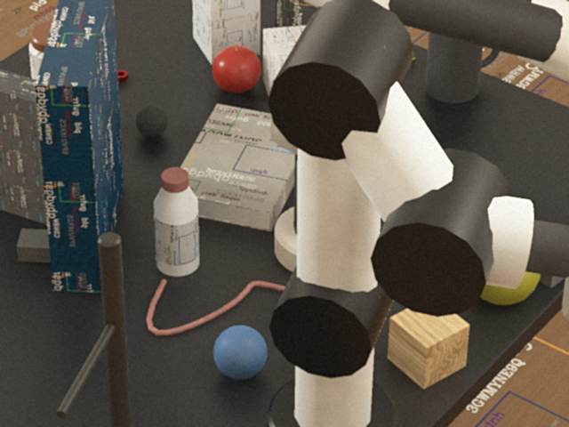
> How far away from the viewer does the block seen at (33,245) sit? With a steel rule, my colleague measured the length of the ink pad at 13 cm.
212 cm
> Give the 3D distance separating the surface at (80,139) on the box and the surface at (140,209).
26 cm
